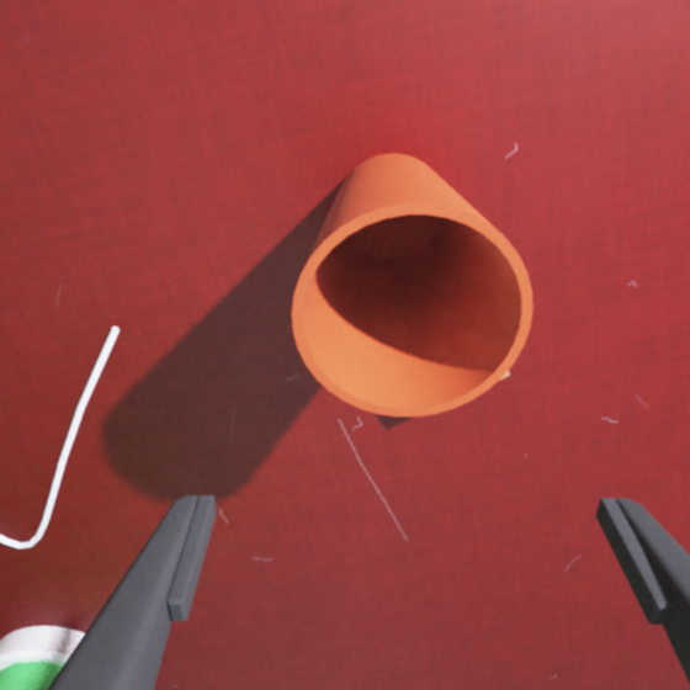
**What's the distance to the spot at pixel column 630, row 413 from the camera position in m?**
0.315

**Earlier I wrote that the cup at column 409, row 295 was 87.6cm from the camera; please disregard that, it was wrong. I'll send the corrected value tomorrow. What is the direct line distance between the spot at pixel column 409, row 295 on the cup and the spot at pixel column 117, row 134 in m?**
0.136

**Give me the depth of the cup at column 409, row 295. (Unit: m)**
0.242

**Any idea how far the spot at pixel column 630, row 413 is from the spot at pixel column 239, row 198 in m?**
0.224

